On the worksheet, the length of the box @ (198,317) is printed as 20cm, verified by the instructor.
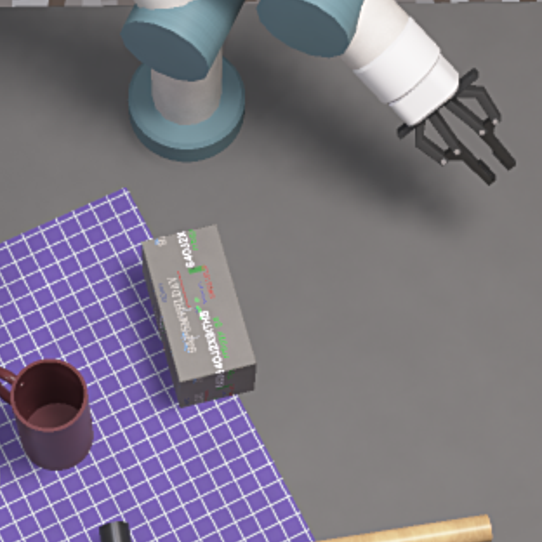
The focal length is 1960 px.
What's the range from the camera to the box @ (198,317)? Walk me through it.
Physical span = 20.0 cm (your figure)
Edges: (176, 234), (221, 396)
Span in the image = √((221 − 176)² + (396 − 234)²) = 168 px
Depth = focal length × physical span / span in the image = 1960 × 20.0 / 168 = 233.3 cm
